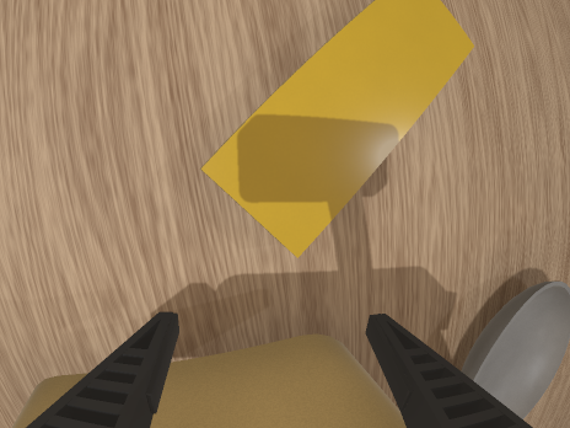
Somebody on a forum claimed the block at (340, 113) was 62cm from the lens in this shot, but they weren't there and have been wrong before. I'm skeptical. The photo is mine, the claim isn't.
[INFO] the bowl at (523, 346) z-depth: 20.6cm
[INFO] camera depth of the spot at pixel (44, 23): 10cm
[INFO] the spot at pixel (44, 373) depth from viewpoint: 11.8cm
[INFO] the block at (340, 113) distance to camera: 11.6cm
